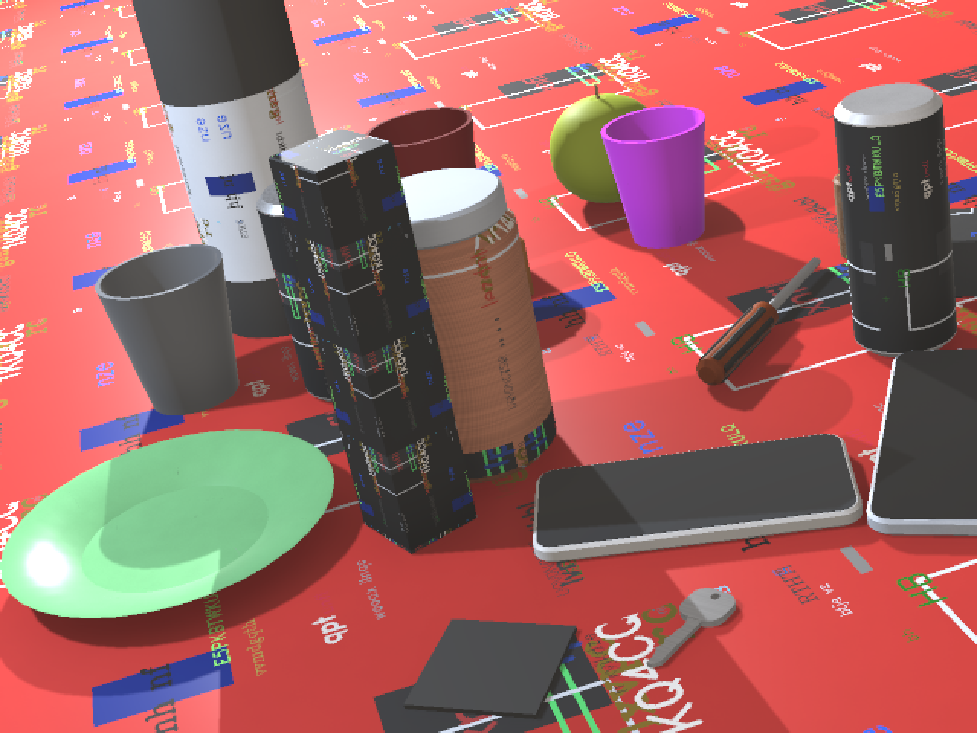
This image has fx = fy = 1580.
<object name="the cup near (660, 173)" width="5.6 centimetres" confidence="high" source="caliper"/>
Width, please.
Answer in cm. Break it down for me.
Physical size = 5.6 cm, as given
So the width is 5.6 cm.
